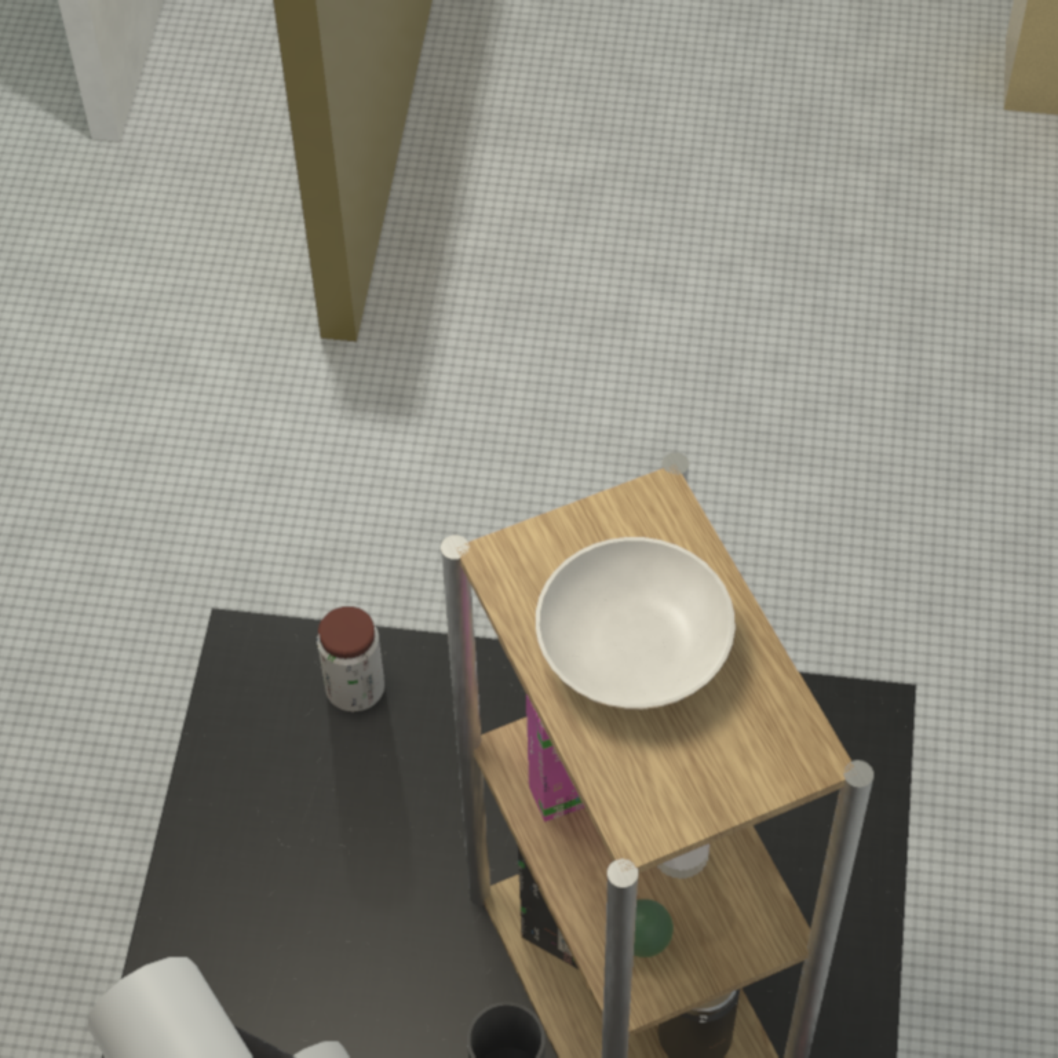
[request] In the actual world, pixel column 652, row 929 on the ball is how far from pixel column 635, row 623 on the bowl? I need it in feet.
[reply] 1 ft
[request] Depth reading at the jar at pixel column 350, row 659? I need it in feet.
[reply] 7.9 ft
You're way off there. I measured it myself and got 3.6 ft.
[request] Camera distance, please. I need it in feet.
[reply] 3.6 ft
